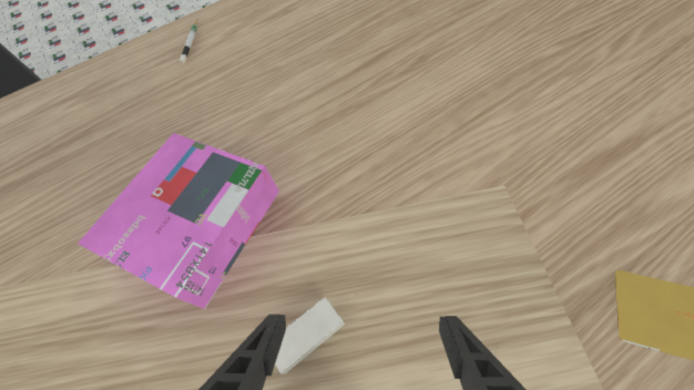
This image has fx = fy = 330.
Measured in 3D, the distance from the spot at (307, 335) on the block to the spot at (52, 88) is 49 centimeters.
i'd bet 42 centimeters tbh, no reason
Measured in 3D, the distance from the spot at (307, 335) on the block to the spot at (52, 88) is 49 centimeters.
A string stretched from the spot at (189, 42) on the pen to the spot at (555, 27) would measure 47 centimeters.
